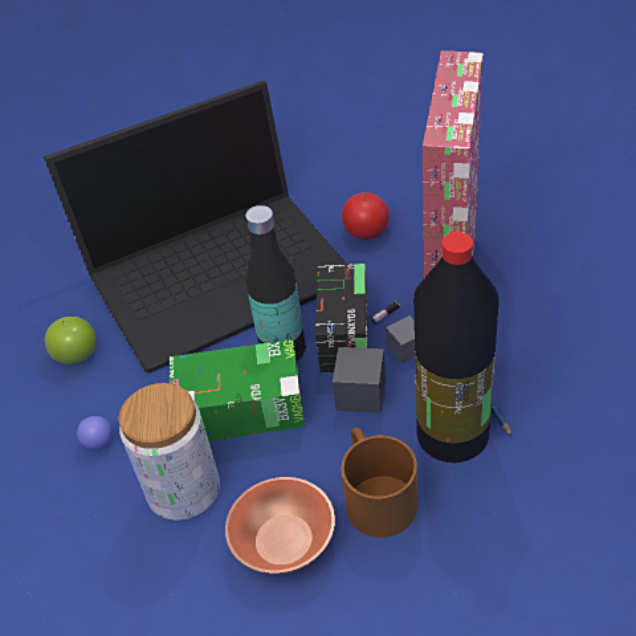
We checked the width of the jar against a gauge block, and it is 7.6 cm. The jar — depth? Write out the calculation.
True span ≈ 7.6 cm (your figure)
Edges: (132, 463), (206, 439)
Apparent span = √((206 − 132)² + (463 − 439)²) = 78 px
Focal length ≈ 950 px
Depth = focal length × true span ÷ apparent span = 950 × 7.6 ÷ 78 = 92.6 cm
